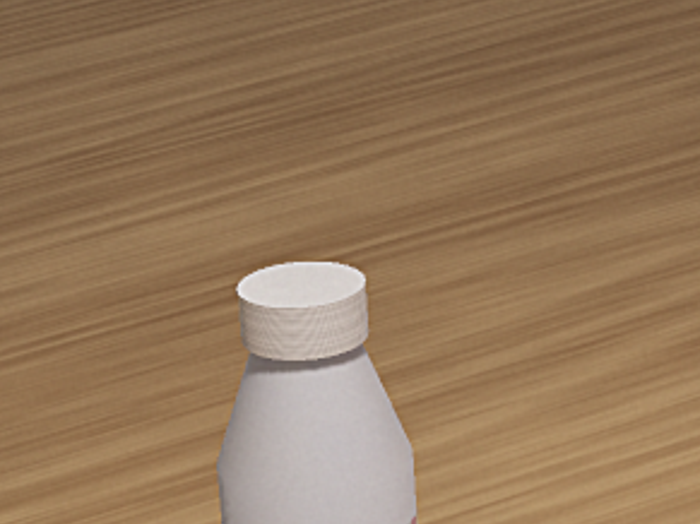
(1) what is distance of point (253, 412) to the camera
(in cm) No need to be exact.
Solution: 85 cm.
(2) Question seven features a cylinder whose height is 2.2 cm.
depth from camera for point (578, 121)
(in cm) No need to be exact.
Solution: 140 cm.
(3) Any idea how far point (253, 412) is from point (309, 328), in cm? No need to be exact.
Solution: 3 cm.
